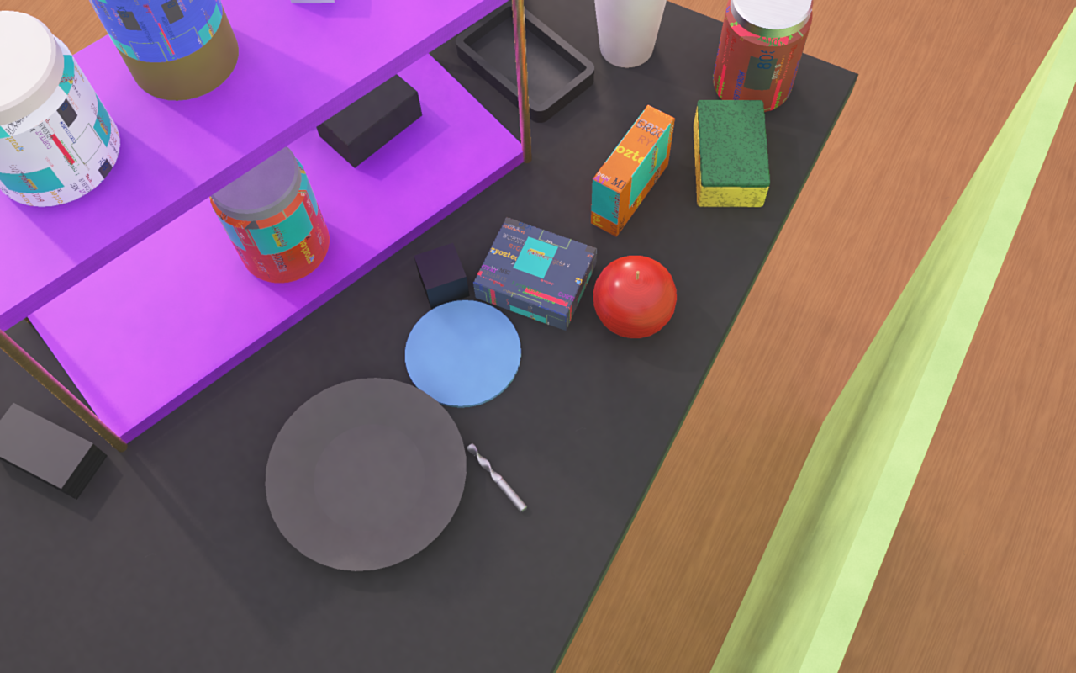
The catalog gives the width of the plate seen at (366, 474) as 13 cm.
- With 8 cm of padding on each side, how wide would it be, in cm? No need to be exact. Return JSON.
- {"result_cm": 29}
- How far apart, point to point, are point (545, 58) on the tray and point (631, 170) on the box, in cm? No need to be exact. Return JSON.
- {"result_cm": 17}
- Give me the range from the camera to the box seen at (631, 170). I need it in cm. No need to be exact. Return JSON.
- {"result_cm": 73}
